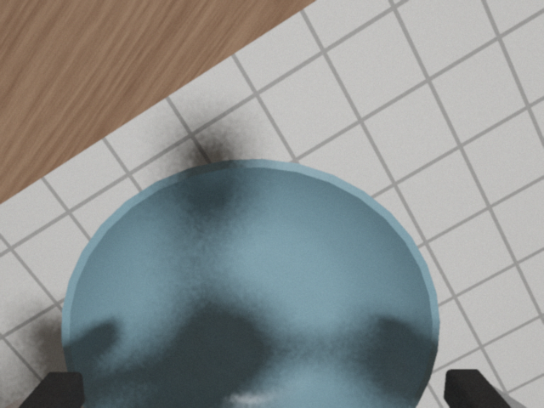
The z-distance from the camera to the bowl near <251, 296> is 0.18 metres.
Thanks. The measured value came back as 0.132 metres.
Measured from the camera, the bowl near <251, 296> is 0.132 metres away.
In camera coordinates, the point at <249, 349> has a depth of 0.137 metres.
